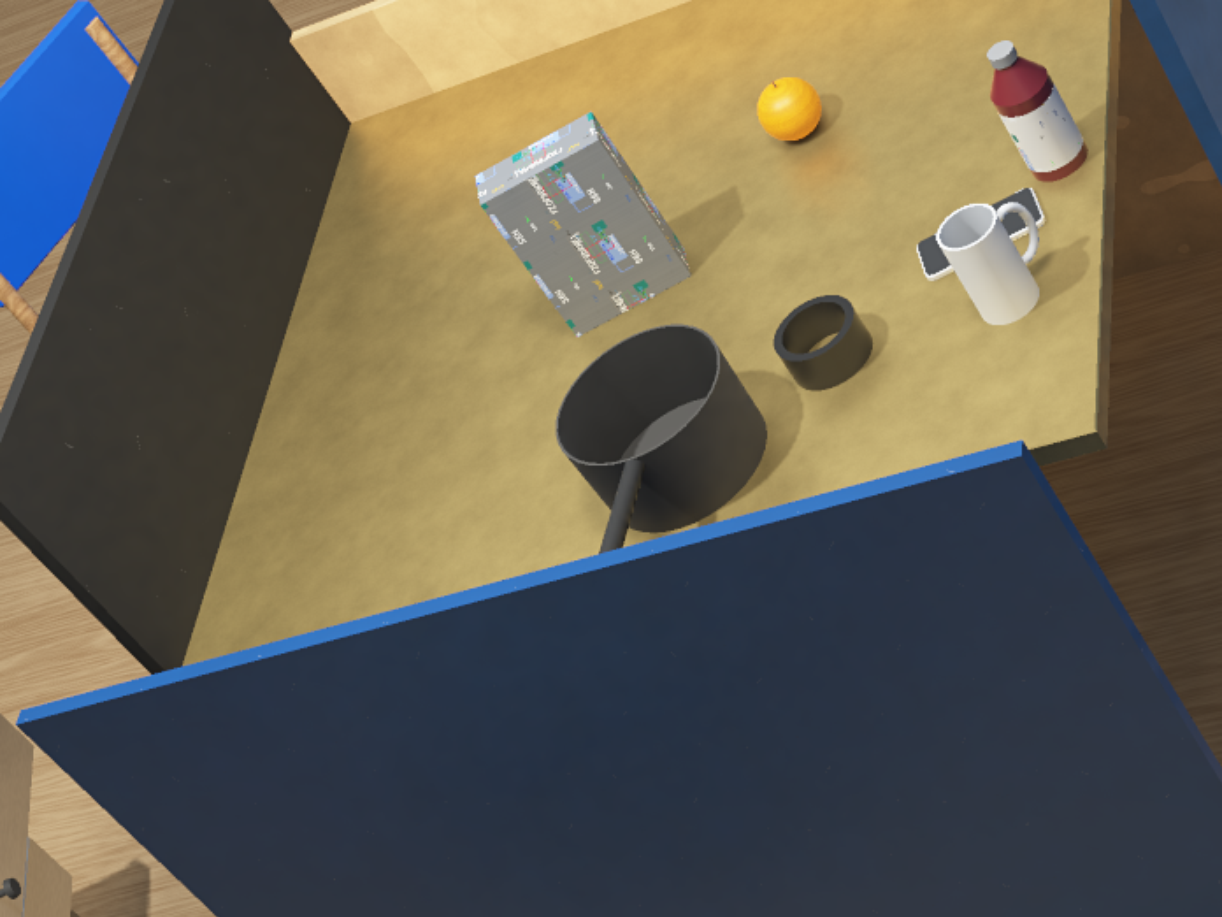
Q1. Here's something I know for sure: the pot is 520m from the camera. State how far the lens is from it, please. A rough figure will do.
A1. It looks closer to 3.1m, so I'd double-check that 520m.

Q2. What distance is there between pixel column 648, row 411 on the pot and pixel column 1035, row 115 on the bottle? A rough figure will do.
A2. 0.5m

